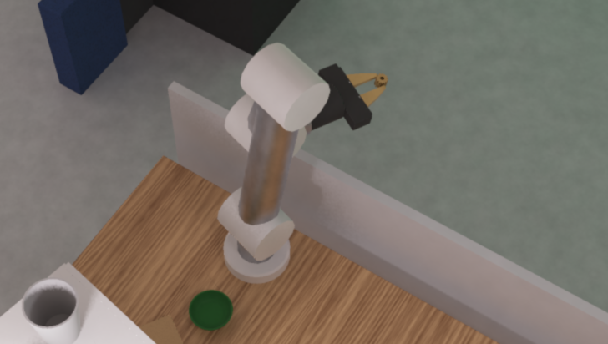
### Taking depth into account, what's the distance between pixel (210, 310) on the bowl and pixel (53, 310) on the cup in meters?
It comes to 0.45 m.

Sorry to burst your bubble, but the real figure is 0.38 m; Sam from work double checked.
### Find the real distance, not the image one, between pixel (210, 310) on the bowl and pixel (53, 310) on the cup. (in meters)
Using the given value, 0.38 m.

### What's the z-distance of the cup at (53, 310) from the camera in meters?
Depth: 1.36 m.

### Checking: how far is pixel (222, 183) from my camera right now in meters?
The camera is 1.91 m from pixel (222, 183).

